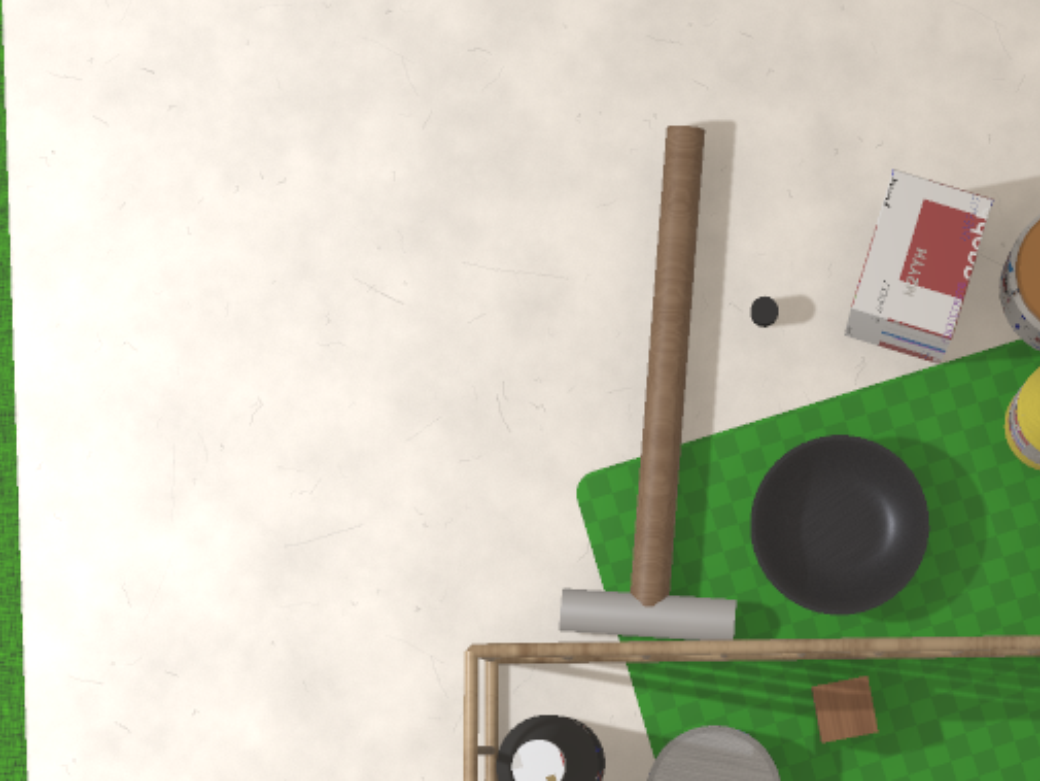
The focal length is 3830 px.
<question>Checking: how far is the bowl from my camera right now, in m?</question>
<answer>Around 2.46 m.</answer>
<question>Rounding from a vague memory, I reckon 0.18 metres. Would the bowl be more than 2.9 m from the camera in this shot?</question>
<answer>no</answer>
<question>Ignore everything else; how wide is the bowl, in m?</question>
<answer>About 0.11 m across.</answer>
